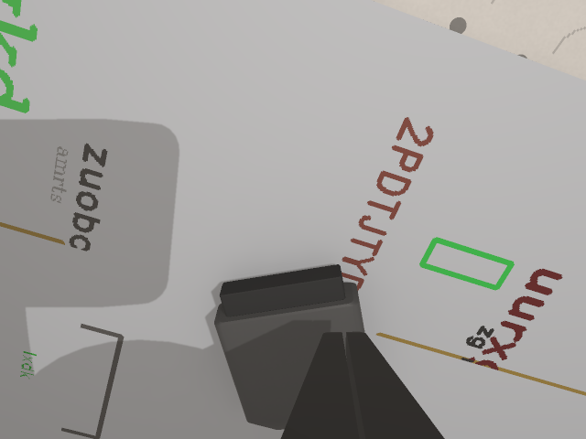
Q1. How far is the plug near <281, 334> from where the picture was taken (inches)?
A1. It's 5.1 in away.

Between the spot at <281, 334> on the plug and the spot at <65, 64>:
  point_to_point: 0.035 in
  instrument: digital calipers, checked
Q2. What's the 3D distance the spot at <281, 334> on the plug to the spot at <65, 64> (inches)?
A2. About 3.2 in, going by the photo. Is 0.035 in a typo?

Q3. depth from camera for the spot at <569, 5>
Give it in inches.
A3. Estimated at 4.1 in.

